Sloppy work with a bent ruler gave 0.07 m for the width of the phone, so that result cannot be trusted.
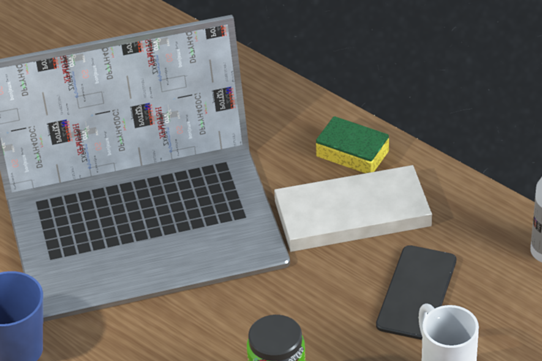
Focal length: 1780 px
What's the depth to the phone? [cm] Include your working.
True size ~ 7.4 cm
Edge pixels: (390, 282), (442, 302)
Apparent size = sqrt((442 - 390)**2 + (302 - 282)**2) = 56 px
Distance = focal length * true size / apparent size = 1780 * 7.4 / 56 = 235.2 cm
